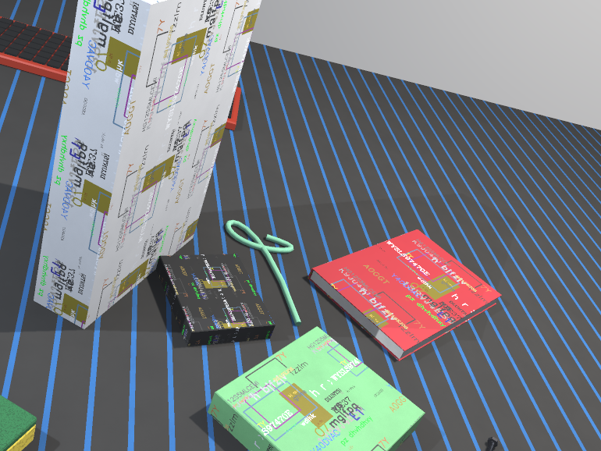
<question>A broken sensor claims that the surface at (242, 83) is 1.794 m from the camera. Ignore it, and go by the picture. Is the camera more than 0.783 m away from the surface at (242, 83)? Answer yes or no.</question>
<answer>yes</answer>
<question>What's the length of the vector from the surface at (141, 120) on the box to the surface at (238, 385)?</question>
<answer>approximately 0.239 m</answer>
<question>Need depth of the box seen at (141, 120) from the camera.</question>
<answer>approximately 0.569 m</answer>
